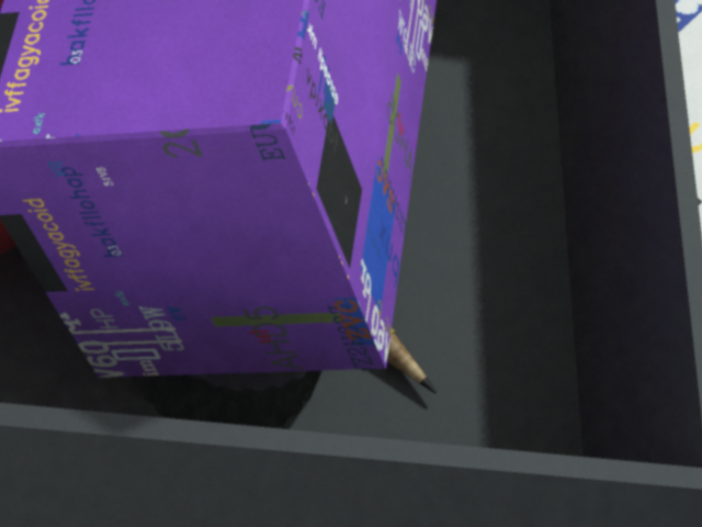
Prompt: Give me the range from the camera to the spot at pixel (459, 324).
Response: Roughly 48.8 cm.

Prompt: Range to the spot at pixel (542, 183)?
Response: Maybe 51.6 cm.

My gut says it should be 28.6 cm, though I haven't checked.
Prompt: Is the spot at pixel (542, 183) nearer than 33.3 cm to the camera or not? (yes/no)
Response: No.

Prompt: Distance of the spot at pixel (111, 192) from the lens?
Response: About 37.4 cm.

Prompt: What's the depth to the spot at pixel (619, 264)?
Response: Looks like 46.4 cm.

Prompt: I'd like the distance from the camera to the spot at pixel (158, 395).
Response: Roughly 45.4 cm.

